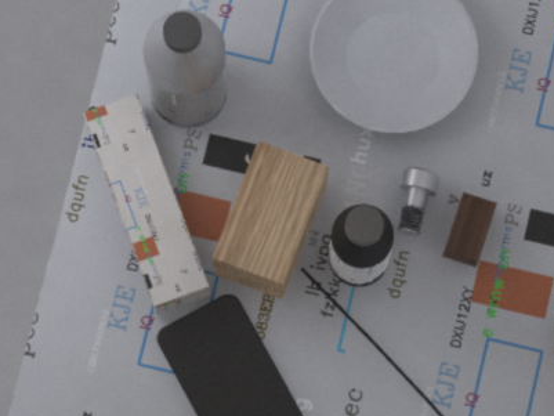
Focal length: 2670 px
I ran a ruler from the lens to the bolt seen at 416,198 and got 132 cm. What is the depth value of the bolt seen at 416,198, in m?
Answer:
1.32
